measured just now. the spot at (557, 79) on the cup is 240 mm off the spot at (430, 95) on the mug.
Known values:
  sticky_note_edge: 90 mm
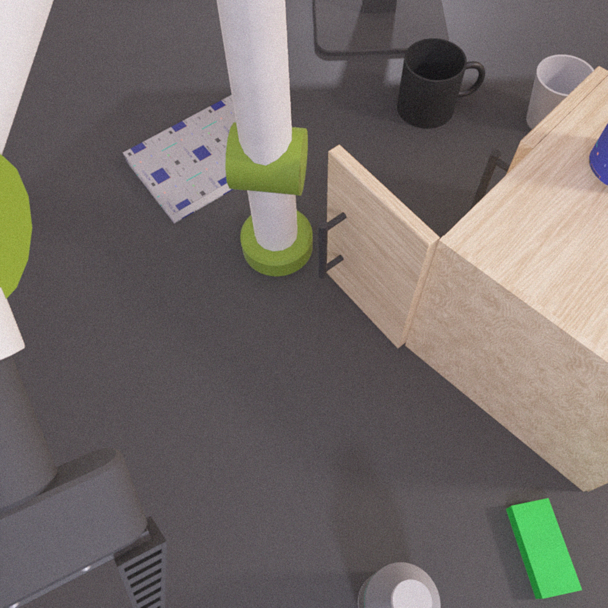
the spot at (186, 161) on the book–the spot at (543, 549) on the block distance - 805 mm
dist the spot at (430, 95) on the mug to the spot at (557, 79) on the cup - 240 mm
